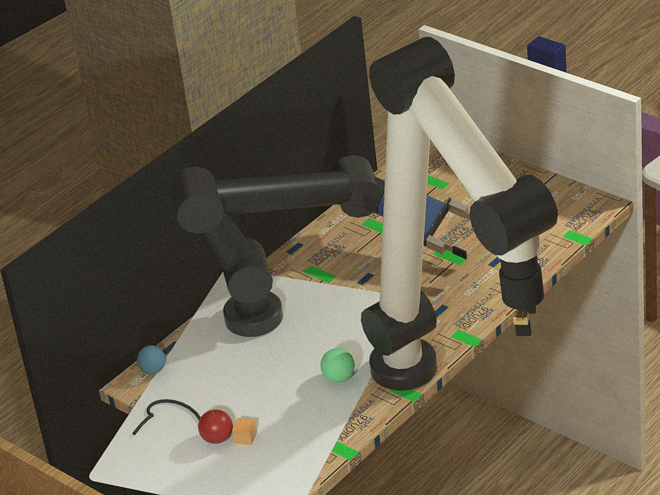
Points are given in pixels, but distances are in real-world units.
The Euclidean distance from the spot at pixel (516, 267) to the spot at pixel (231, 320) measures 0.88m.
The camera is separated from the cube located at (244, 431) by 3.88m.
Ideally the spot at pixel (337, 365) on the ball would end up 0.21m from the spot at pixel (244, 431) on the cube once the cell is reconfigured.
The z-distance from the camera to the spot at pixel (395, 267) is 3.8m.
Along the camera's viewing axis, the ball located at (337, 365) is 3.97m out.
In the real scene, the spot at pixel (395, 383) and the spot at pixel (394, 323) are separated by 0.14m, point to point.
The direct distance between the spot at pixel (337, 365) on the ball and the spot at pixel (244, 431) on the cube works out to 0.23m.
